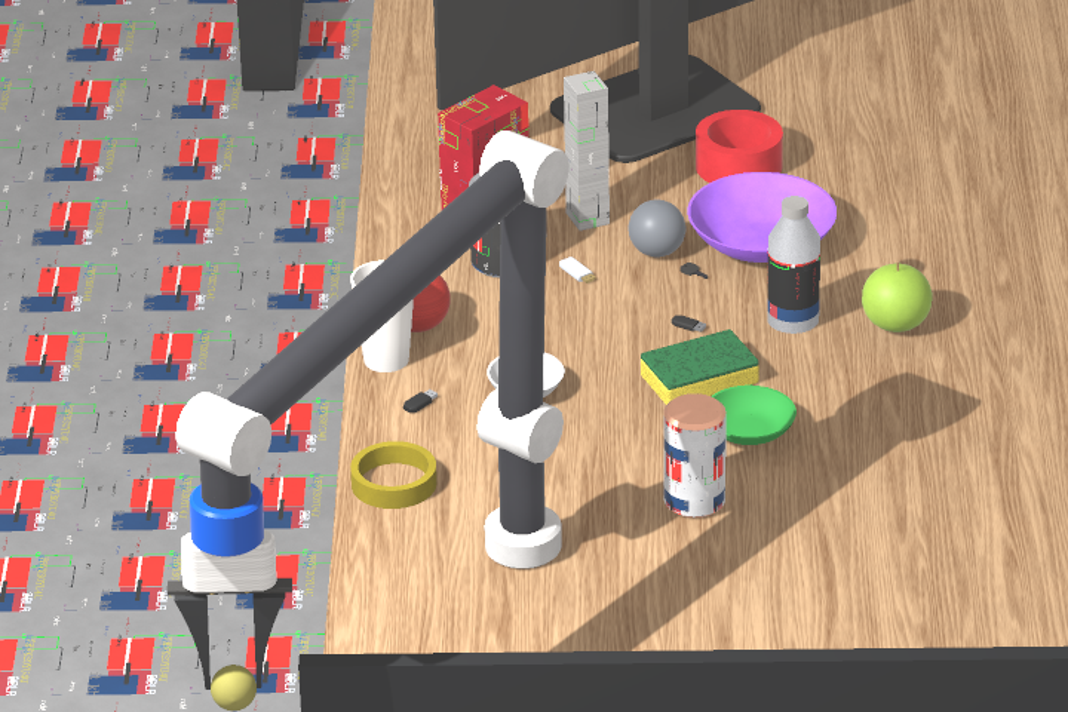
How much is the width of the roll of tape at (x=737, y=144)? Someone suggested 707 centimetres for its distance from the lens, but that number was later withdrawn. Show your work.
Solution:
Depth ≈ 546.2 cm
Edges: (696, 146), (782, 146)
Size in pixels = 782 - 696 = 86 px
Focal length ≈ 4600 px
Actual size = depth · size in pixels / focal length = 546.2 · 86 / 4600 = 10.2 cm
